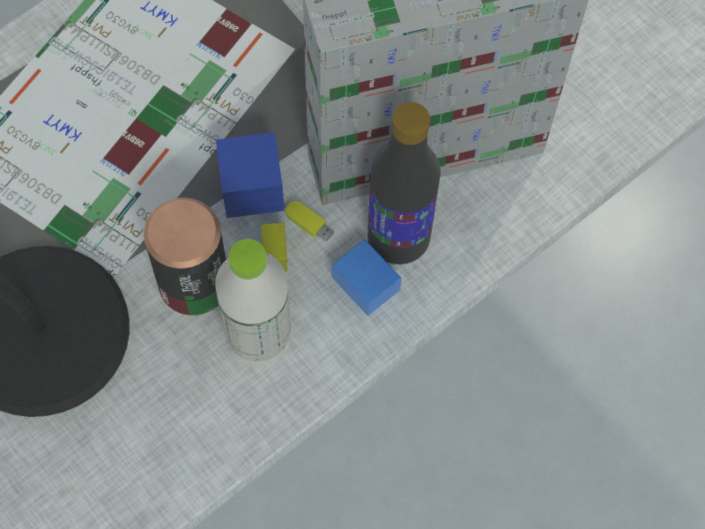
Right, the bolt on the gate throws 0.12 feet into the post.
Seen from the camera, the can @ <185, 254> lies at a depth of 4 feet.
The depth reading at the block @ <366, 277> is 4.3 feet.
